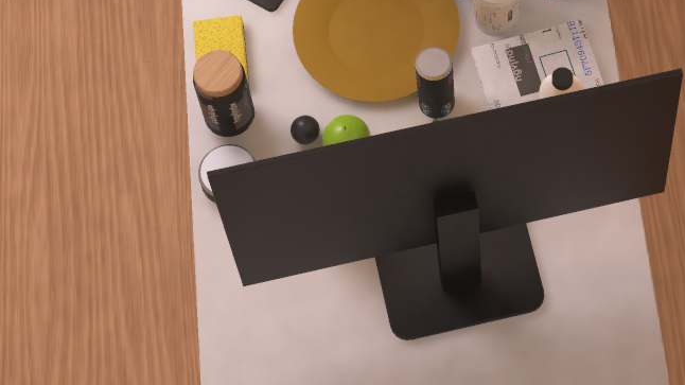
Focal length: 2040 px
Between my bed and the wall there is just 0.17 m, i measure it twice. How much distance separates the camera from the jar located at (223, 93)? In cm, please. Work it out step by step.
Actual size ~ 7.3 cm
Opposite edges: (198, 101), (248, 85)
Size in pixels = sqrt((248 - 198)**2 + (101 - 85)**2) = 52 px
Distance = focal length * actual size / size in pixels = 2040 * 7.3 / 52 = 286.4 cm
